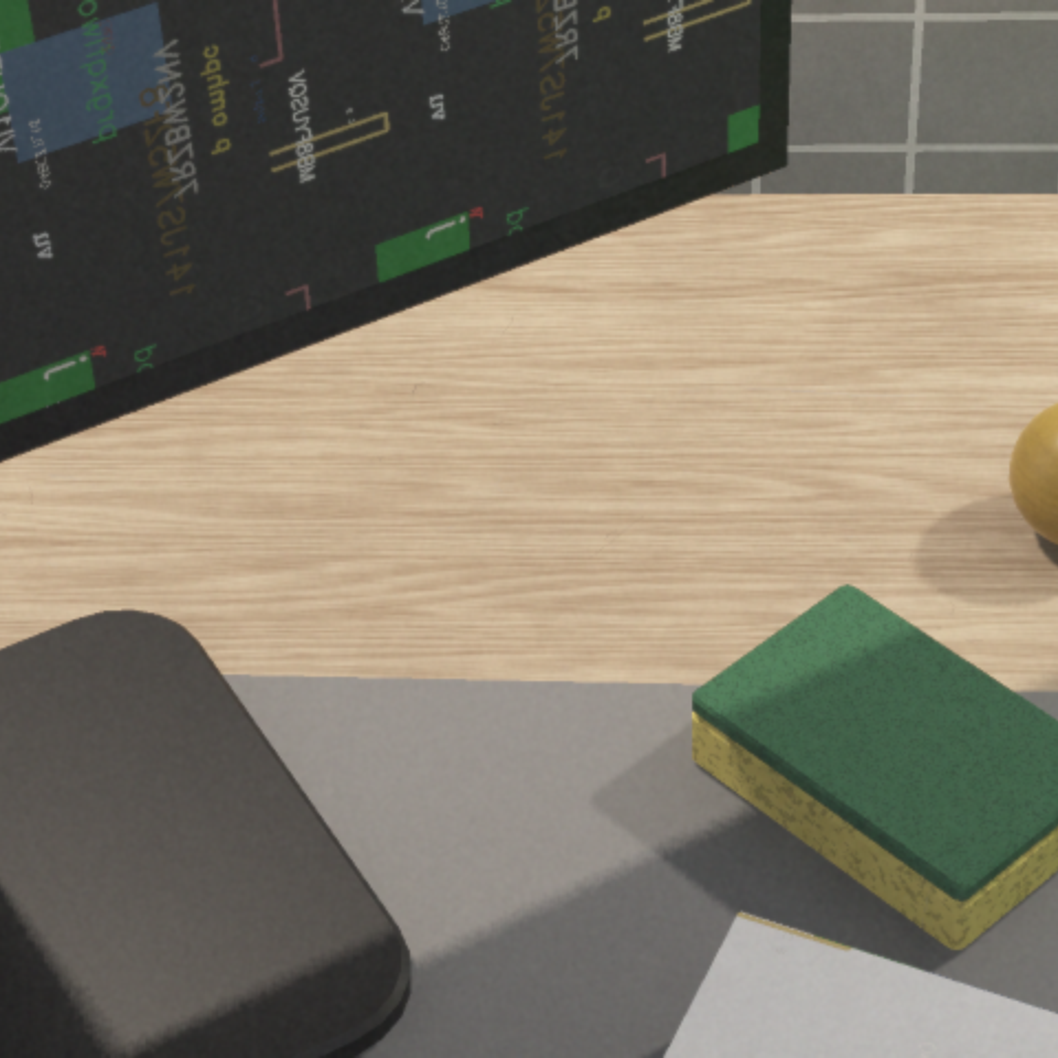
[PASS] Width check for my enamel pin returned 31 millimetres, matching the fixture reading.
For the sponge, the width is 65 millimetres.
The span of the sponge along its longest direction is 97 millimetres.
